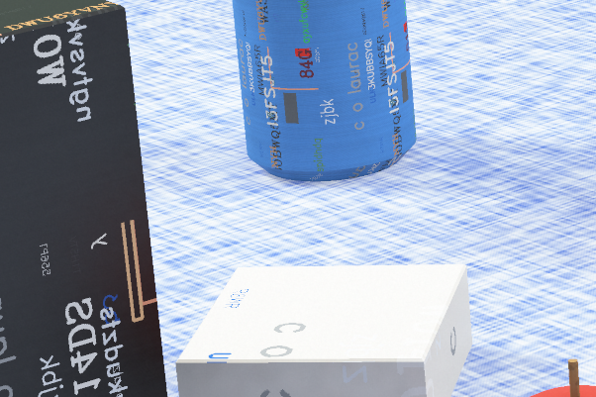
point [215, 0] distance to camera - 56.3 inches
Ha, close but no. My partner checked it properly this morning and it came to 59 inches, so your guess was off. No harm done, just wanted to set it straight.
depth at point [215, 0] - 59 inches
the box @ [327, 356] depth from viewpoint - 37 inches
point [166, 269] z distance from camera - 44.2 inches
